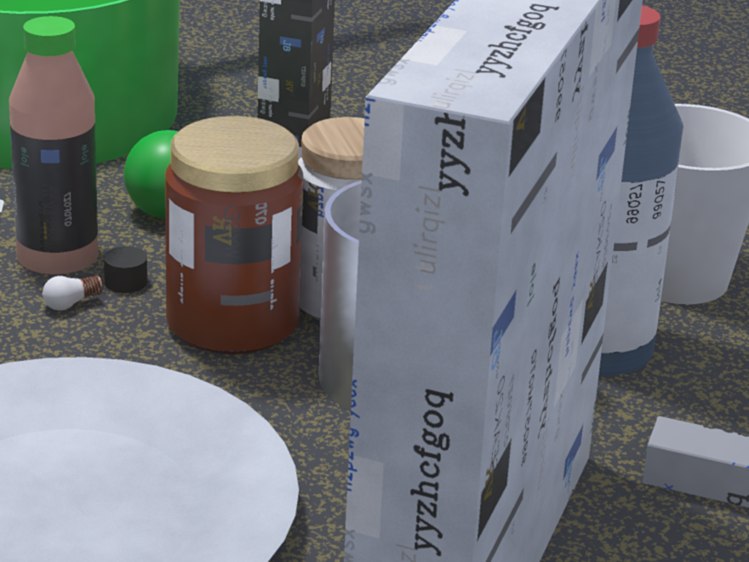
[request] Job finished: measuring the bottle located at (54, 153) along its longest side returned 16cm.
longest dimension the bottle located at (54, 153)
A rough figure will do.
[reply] 16cm
